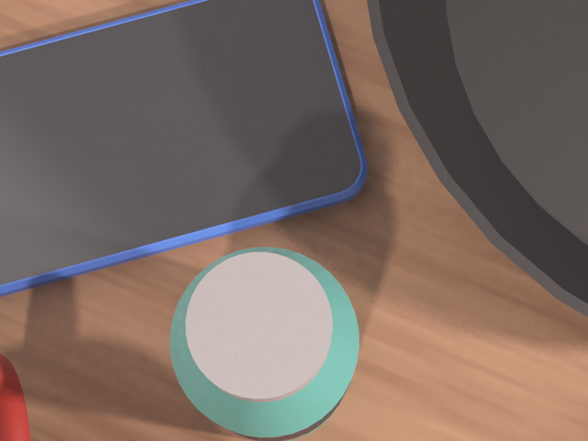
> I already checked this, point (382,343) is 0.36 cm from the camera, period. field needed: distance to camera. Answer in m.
That 0.36 cm doesn't fit this picture. I'd estimate 0.36 metres.
